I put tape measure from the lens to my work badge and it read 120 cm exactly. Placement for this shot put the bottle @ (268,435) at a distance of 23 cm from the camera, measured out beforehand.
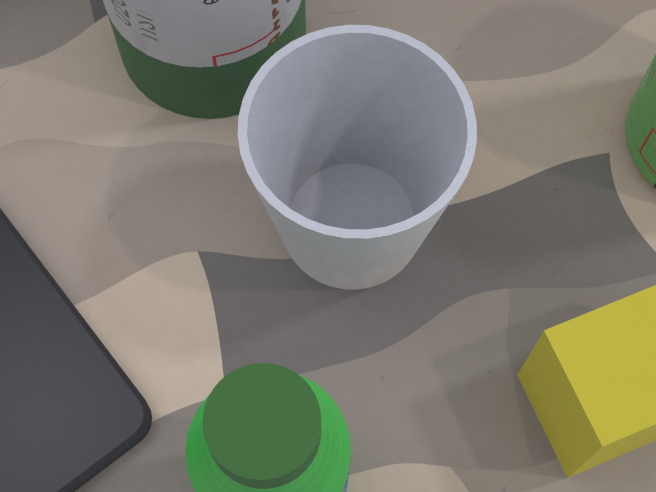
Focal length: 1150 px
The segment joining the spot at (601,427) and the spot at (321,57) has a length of 12 cm.
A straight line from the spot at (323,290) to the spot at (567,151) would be 9 cm long.
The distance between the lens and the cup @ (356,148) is 35 cm.
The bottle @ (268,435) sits 23 cm from the camera.
